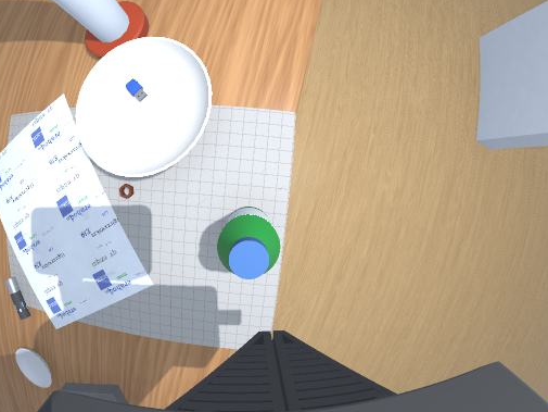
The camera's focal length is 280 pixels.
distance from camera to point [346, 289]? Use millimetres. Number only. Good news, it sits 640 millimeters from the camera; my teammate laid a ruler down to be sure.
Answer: 640
